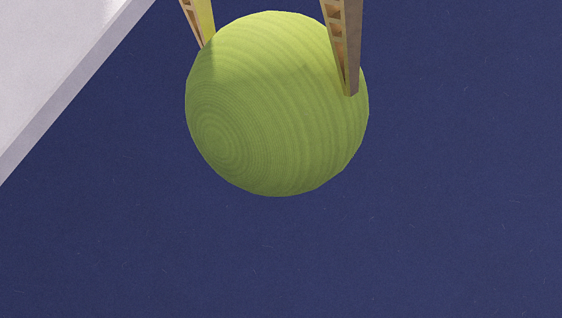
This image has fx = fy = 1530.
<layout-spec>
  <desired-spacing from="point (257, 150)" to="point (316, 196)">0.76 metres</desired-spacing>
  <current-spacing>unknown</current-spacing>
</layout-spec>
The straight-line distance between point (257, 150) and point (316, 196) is 0.968 metres.
